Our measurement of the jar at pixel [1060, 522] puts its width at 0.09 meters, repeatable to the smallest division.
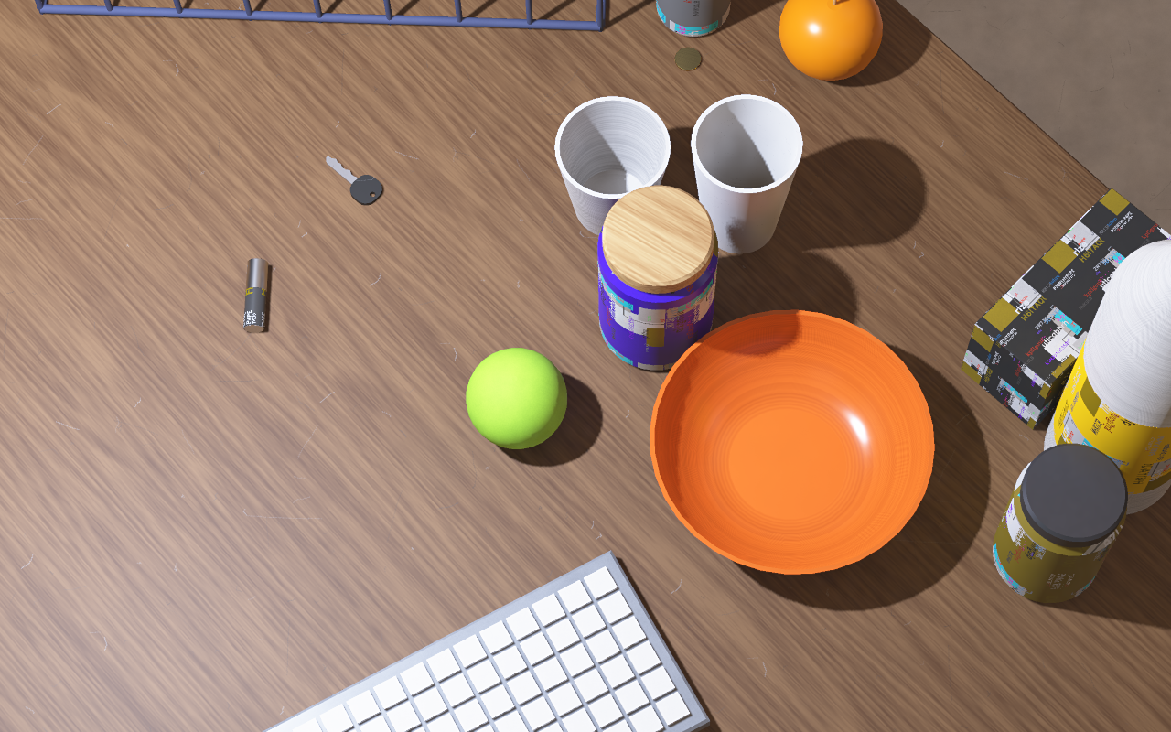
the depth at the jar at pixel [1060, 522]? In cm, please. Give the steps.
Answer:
True span ≈ 9.0 cm (given)
Edge pixels: (1010, 498), (1110, 548)
Span in the image = √((1110 − 1010)² + (548 − 498)²) = 112 px
Focal length ≈ 2490 px
Distance = focal length × true span ÷ span in the image = 2490 × 9.0 ÷ 112 = 200.1 cm
